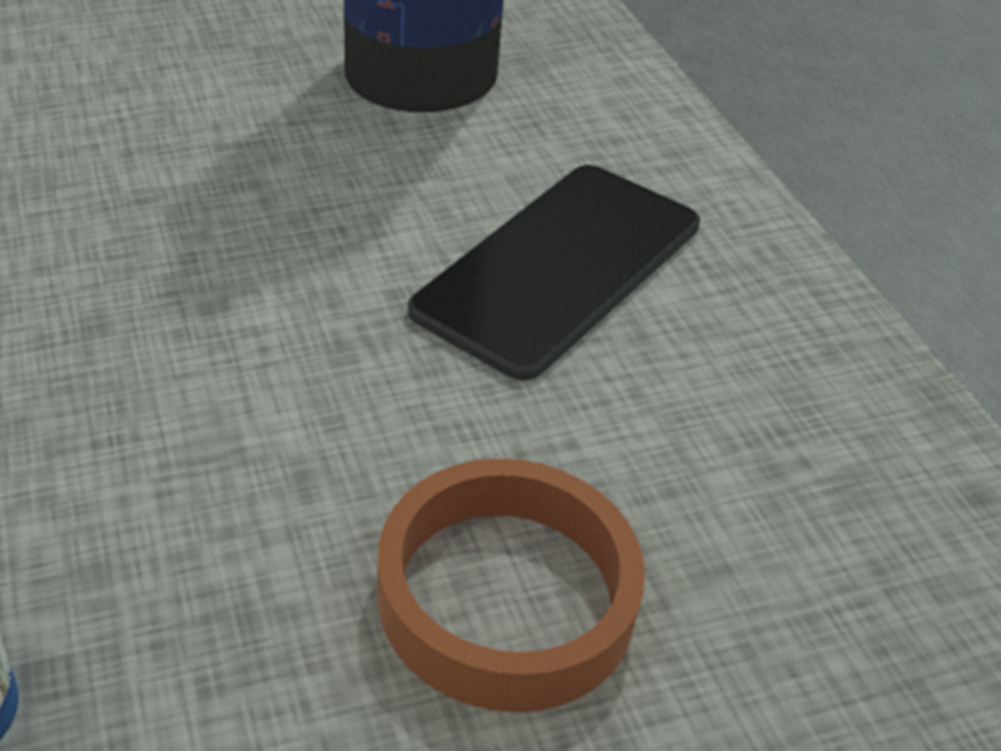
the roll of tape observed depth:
46.4 cm
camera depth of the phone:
56.3 cm
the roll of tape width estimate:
9 cm
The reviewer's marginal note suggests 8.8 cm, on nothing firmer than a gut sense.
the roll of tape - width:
9 cm
